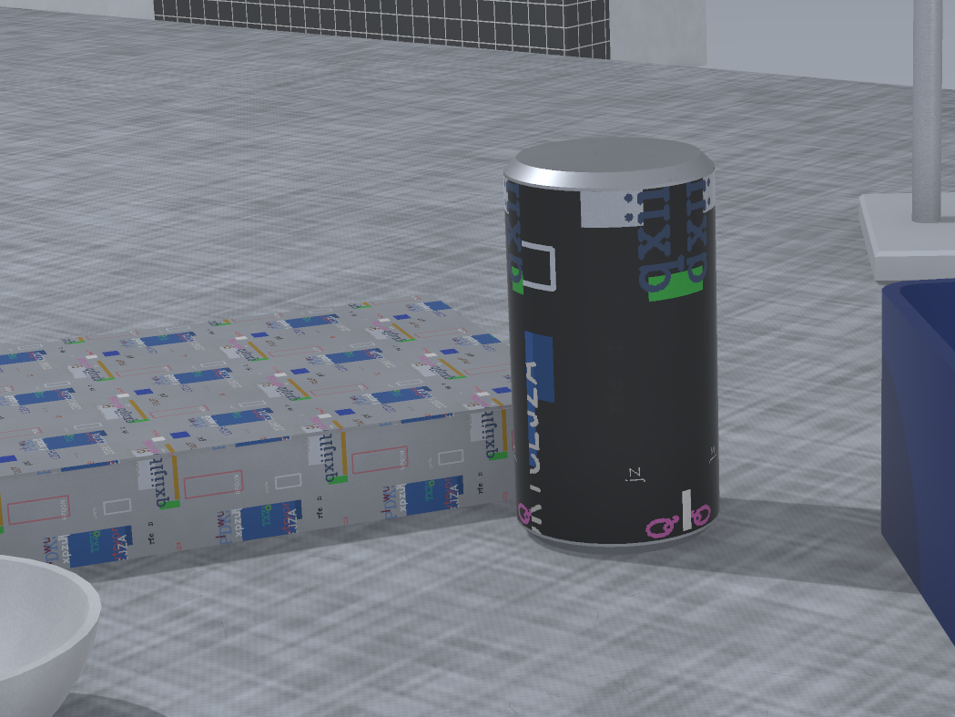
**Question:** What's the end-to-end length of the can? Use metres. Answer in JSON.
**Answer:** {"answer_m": 0.132}

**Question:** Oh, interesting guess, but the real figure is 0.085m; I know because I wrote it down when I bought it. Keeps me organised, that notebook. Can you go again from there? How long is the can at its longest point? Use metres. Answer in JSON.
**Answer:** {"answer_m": 0.085}

